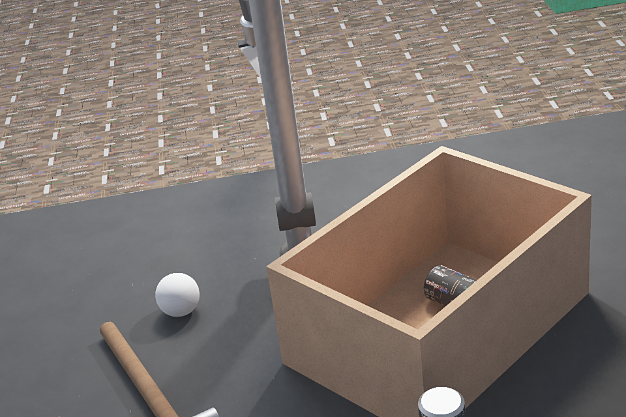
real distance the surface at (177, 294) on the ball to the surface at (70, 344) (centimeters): 18
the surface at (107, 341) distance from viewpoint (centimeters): 156
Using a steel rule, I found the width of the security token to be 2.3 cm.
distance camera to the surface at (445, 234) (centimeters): 169
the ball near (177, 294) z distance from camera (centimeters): 158
